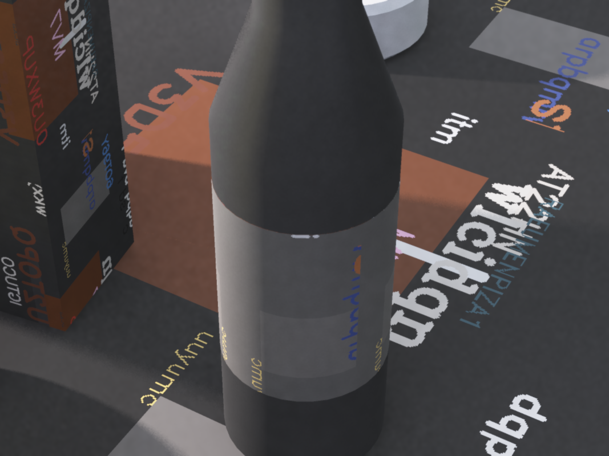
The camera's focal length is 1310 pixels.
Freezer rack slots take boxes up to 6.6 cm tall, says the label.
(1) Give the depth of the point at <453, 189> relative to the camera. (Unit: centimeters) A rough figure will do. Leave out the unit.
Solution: 59
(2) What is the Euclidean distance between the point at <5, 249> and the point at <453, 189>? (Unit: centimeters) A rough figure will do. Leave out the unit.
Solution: 20
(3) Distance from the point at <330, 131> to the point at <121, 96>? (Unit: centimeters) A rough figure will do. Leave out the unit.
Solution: 29
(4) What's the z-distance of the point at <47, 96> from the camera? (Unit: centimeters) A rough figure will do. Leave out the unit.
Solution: 46
